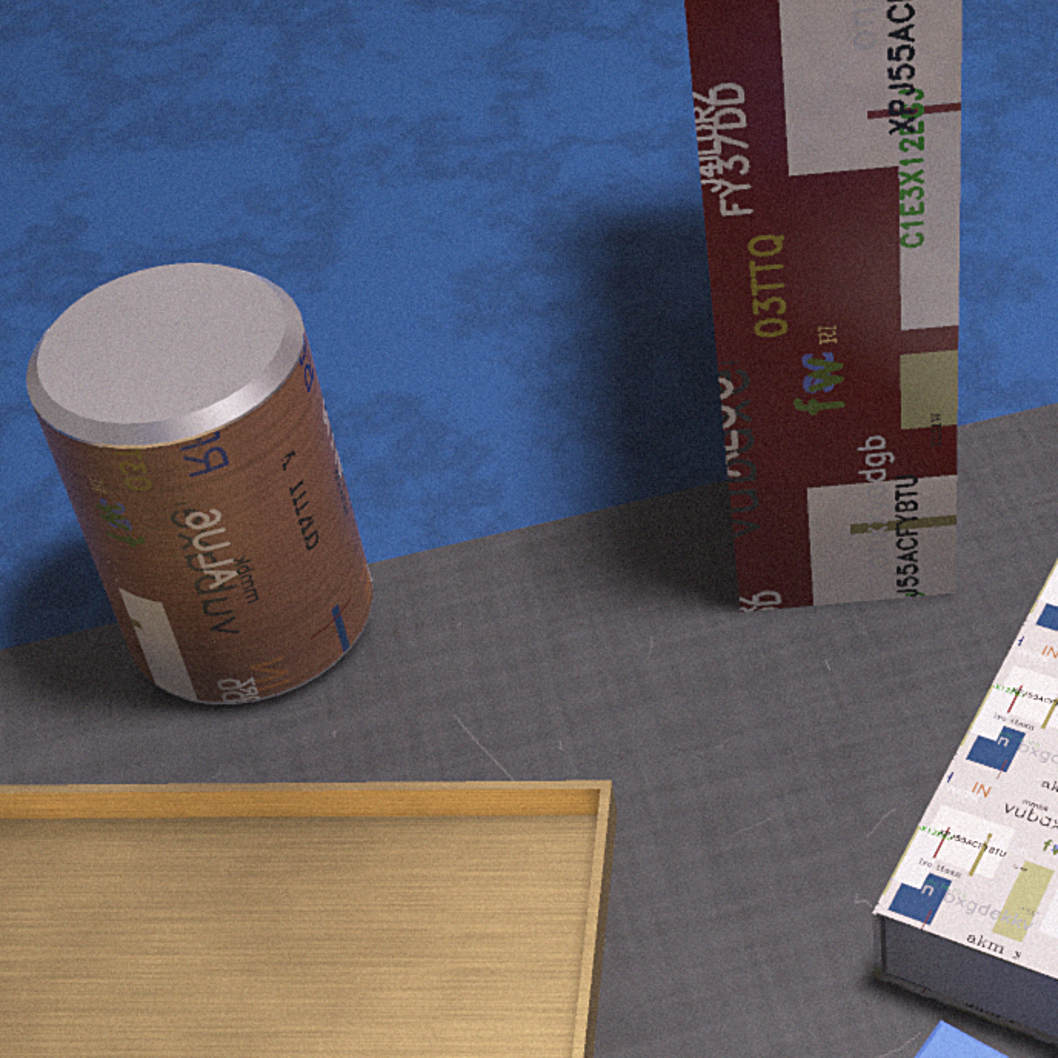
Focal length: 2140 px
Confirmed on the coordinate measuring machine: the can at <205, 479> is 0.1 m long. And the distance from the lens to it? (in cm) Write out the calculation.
Physical size = 10.0 cm, as given
Edge pixels: (132, 274), (295, 687)
Size in pixels = sqrt((295 - 132)^2 + (687 - 274)^2) = 444 px
Depth = focal length * physical size / size in pixels = 2140 * 10.0 / 444 = 48.2 cm
